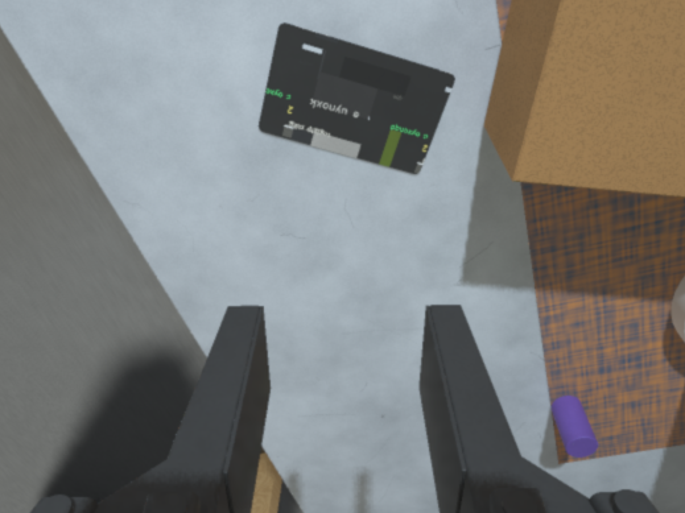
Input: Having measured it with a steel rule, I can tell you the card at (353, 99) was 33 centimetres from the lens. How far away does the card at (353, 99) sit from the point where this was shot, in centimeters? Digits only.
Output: 33
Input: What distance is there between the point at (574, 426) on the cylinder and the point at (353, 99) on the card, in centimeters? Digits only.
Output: 30.2
